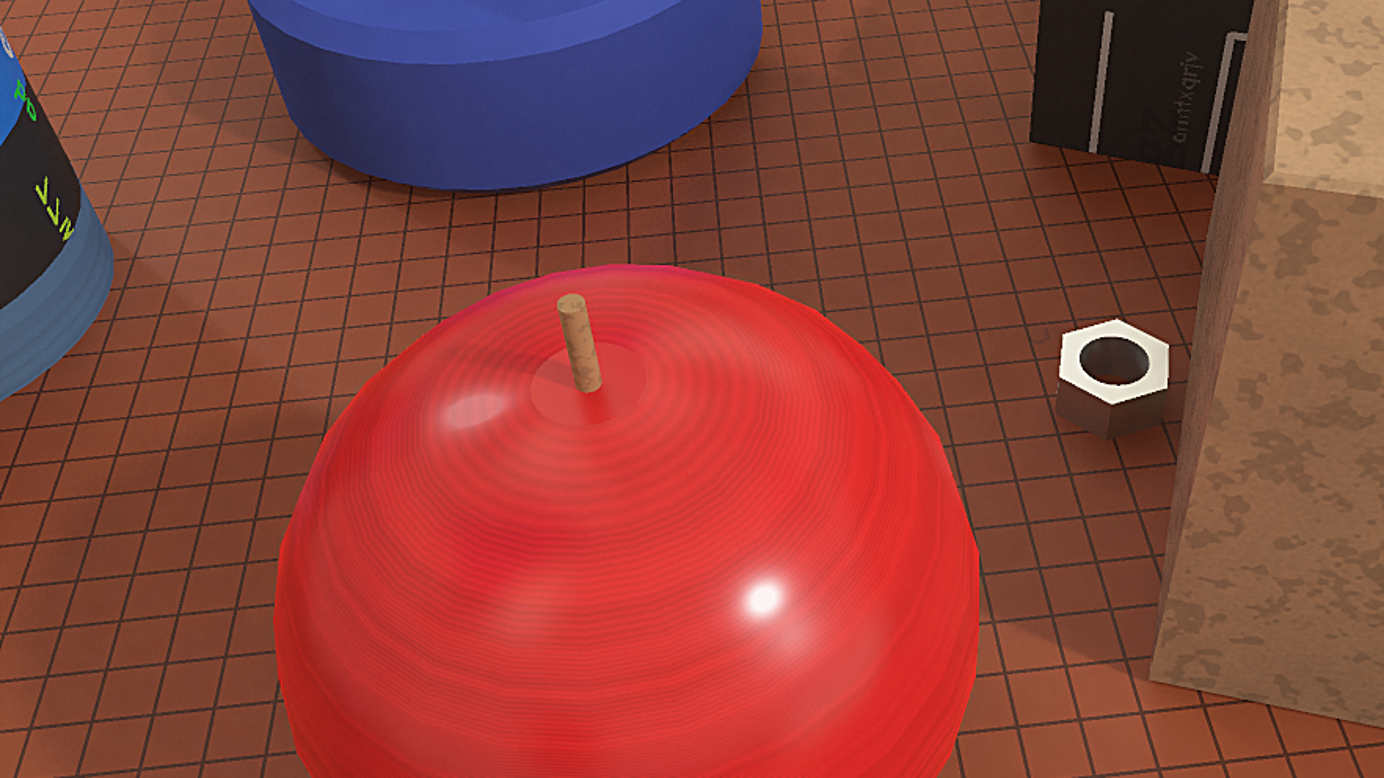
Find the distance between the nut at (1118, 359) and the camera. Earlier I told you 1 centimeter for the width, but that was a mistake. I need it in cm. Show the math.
Physical span ≈ 1.6 cm
Edge pixels: (1060, 375), (1166, 385)
Span in pixels = √((1166 − 1060)² + (385 − 375)²) = 106 px
Focal length ≈ 1430 px
Depth = focal length × physical span / span in pixels = 1430 × 1.6 / 106 = 21.6 cm
